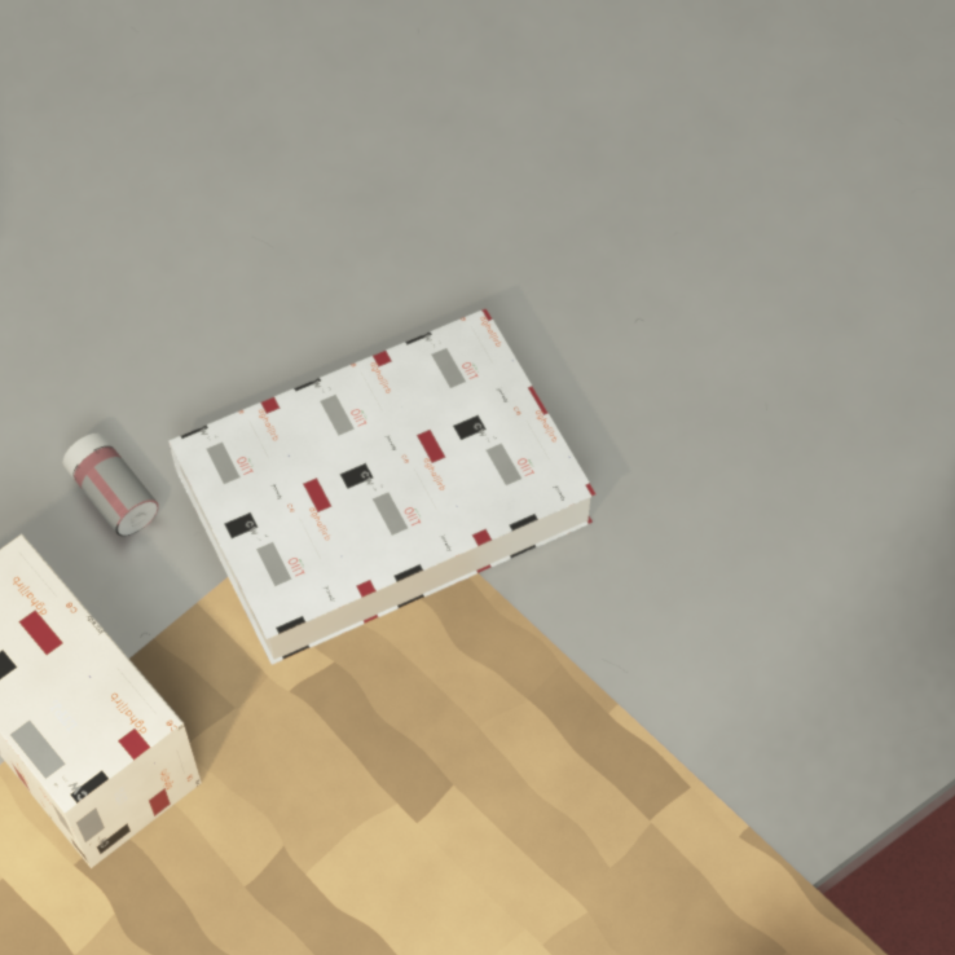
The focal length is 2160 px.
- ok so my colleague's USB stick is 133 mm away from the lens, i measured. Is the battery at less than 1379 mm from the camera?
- yep
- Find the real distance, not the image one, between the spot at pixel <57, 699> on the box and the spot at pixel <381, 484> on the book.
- My estimate is 203 mm.
